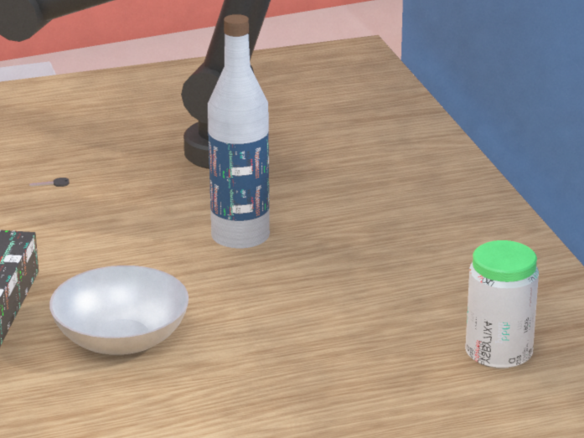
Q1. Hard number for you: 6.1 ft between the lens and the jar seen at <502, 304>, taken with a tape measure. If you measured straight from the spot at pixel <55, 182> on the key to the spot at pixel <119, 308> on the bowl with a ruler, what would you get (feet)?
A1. around 1.1 ft

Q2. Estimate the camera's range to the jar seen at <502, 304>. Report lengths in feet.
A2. 6.1 ft

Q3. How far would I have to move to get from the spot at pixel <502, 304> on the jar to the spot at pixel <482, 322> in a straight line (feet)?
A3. around 0.1 ft

